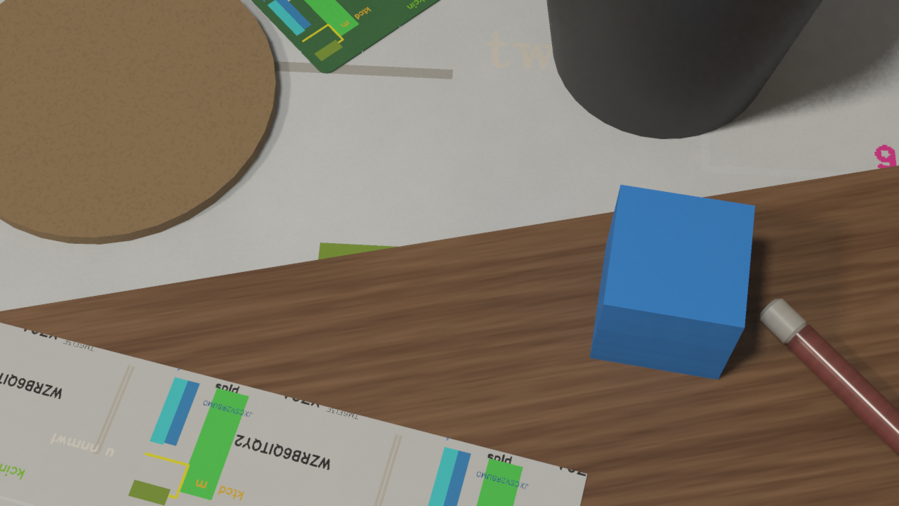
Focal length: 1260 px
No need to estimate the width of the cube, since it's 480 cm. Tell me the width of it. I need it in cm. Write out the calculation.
480 cm can't be right, so I'll go by the picture.
Distance from the camera ≈ 29.6 cm
Edge pixels: (602, 271), (747, 294)
Apparent size = √((747 − 602)² + (294 − 271)²) = 147 px
Real size = distance from the camera × apparent size ÷ focal length = 29.6 × 147 ÷ 1260 = 3.5 cm
